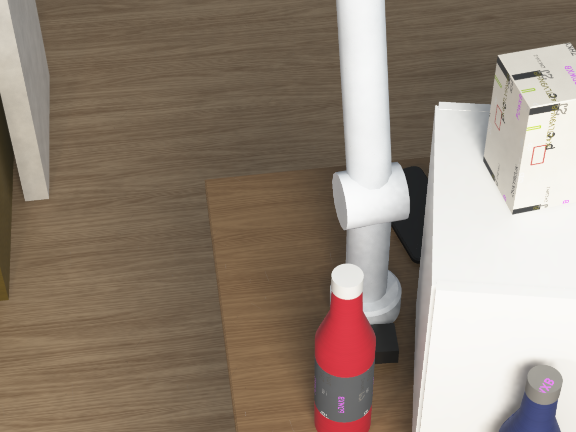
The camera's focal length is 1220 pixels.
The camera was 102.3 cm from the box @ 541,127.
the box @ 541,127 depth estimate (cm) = 102.3
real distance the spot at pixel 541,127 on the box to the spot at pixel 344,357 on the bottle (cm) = 30.5
